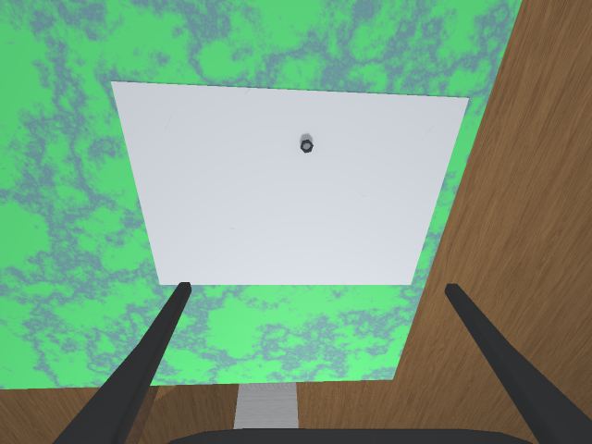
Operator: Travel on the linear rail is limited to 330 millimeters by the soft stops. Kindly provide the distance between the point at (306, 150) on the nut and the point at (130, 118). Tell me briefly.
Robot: 191 millimeters
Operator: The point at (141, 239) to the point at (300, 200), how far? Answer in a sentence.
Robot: The distance is about 215 millimeters.
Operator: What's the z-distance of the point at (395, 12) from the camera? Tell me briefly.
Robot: Somewhere near 269 millimeters.
